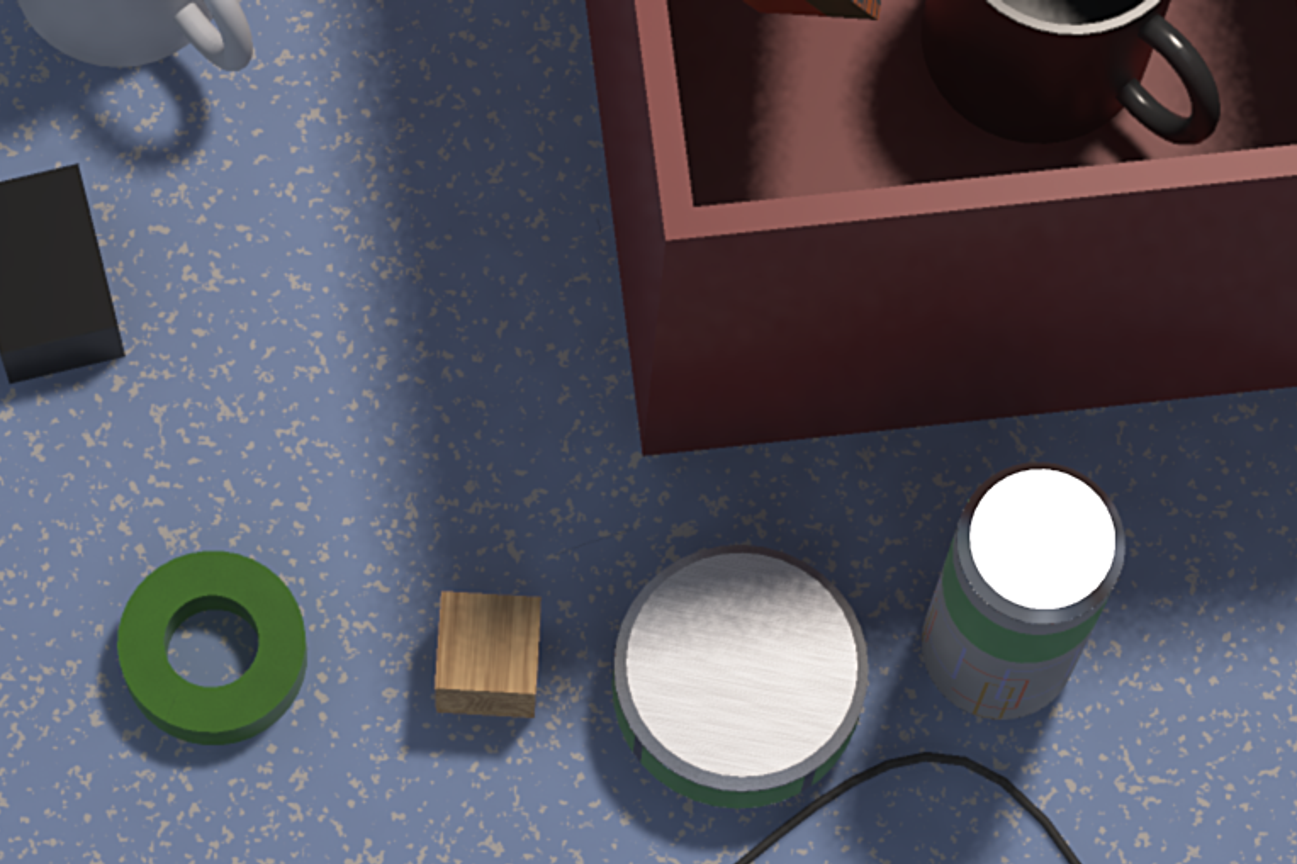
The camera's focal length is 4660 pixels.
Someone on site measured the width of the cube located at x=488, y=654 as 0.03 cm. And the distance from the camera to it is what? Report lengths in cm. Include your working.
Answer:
0.03 cm can't be right, so I'll go by the picture.
True size: about 3.3 cm
Endpoints: (438, 651), (537, 657)
Size in the image = sqrt((537 - 438)^2 + (657 - 651)^2) = 99 px
Depth = focal length * true size / size in the image = 4660 * 3.3 / 99 = 155.3 cm
